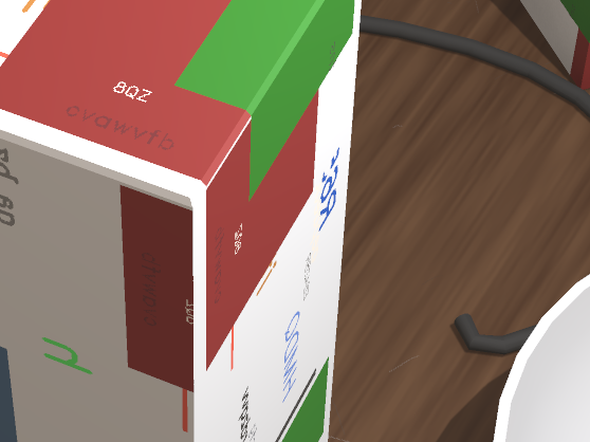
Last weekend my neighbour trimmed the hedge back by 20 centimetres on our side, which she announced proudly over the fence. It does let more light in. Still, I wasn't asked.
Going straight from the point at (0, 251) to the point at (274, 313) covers 5 centimetres.
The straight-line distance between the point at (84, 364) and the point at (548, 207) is 39 centimetres.
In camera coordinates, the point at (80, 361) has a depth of 32 centimetres.
